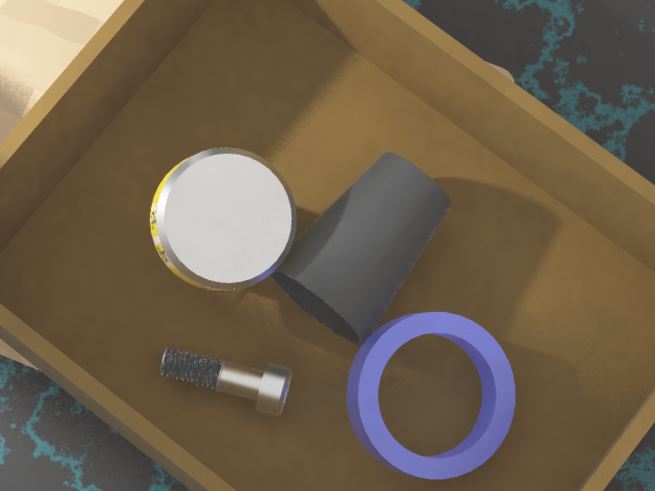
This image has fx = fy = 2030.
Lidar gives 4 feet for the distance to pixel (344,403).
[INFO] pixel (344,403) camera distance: 4 feet
